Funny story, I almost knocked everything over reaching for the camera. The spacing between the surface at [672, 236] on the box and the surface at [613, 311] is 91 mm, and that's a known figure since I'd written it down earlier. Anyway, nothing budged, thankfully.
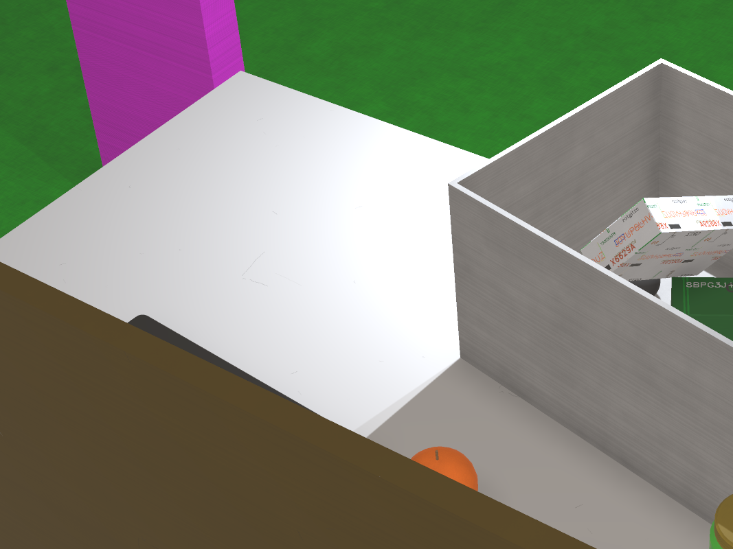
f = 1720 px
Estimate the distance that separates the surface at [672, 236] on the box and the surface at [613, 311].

The answer is 91 mm.

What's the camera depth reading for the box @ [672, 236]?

Depth: 1214 mm.

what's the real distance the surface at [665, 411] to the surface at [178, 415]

Straight line: 481 mm.

